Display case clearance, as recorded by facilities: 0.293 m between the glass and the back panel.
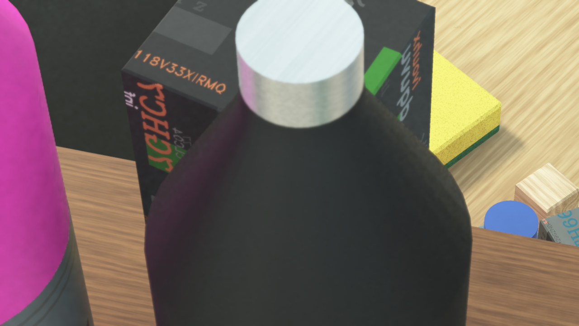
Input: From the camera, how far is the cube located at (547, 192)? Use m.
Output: 1.149 m
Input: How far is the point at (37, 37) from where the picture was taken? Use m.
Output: 1.429 m
